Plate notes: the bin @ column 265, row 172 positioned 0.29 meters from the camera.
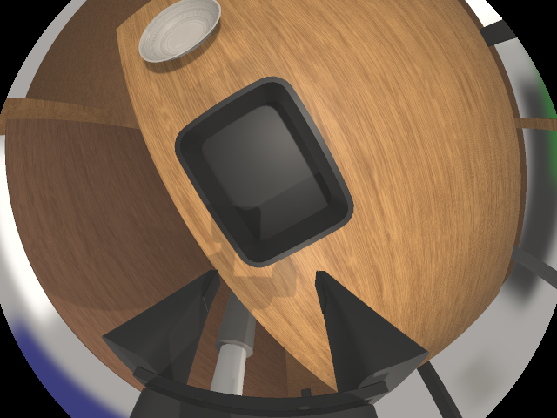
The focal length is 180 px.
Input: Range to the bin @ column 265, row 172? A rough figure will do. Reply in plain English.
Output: According to the information above, 0.29 meters.
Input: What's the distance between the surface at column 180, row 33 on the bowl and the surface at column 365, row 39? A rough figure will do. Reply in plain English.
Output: I get 0.37 meters.
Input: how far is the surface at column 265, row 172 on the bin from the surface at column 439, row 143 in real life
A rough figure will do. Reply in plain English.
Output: 0.39 meters
